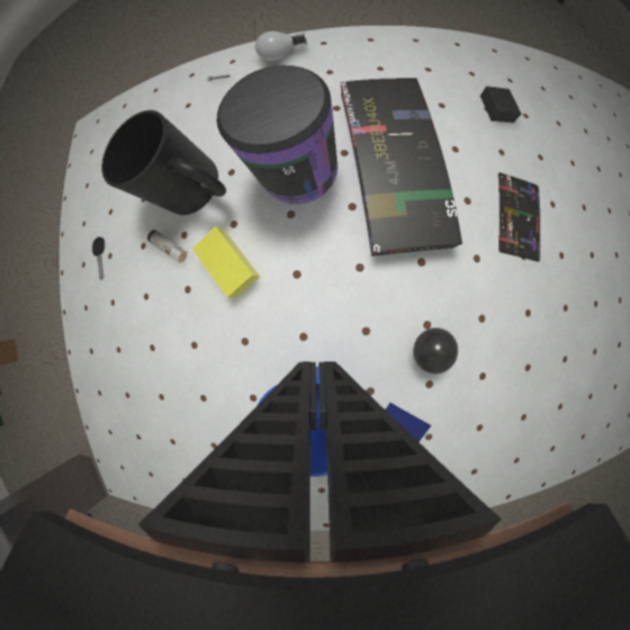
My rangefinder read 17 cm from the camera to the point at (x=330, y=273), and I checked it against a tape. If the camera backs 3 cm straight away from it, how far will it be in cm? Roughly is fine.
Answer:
20 cm
